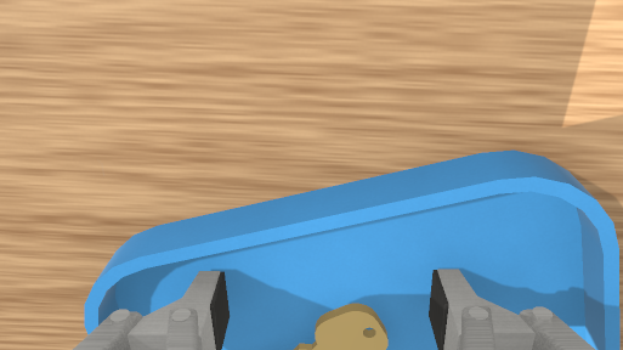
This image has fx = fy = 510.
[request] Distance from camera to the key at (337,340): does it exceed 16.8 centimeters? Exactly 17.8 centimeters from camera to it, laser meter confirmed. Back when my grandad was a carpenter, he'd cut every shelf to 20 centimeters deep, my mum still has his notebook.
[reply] Yes
